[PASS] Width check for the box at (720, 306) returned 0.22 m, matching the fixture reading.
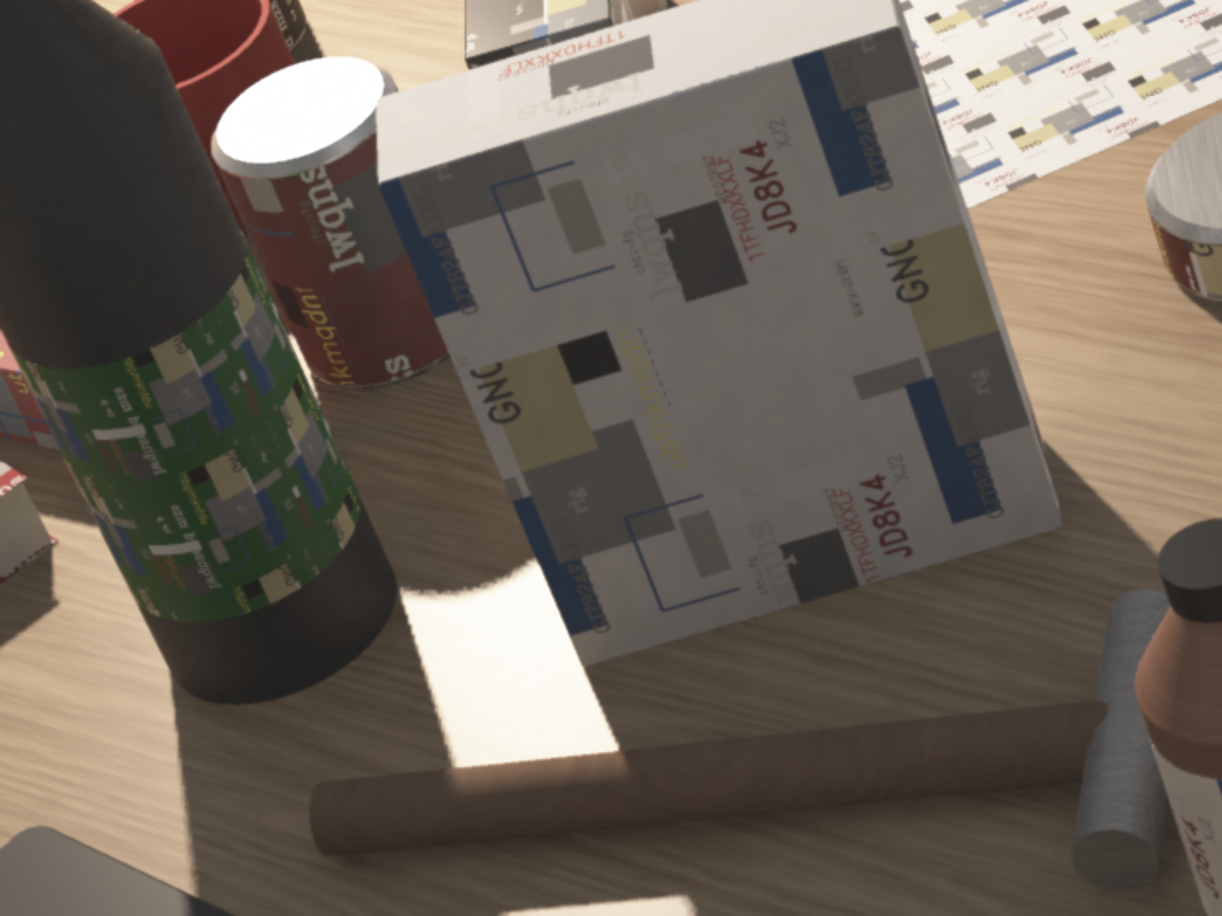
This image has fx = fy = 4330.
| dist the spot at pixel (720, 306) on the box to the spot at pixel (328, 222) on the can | 0.32 m |
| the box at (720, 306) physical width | 0.22 m |
